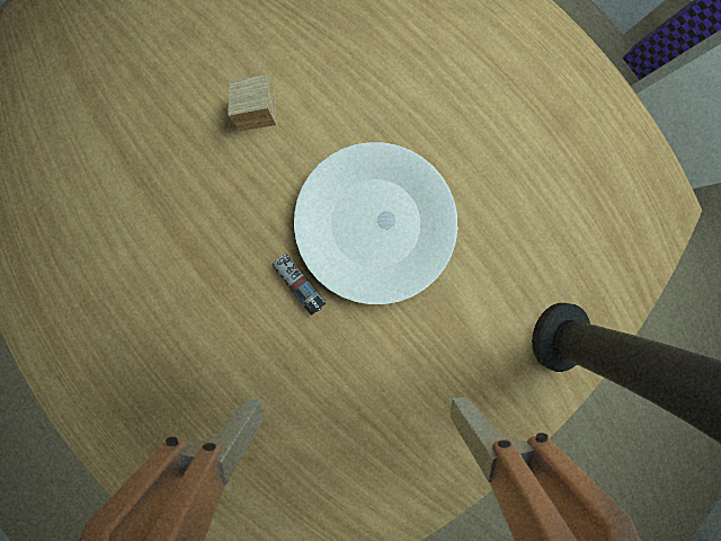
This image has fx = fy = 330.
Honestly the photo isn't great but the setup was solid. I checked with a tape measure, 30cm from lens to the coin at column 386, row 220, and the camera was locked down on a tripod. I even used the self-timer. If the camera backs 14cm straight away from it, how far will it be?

44cm

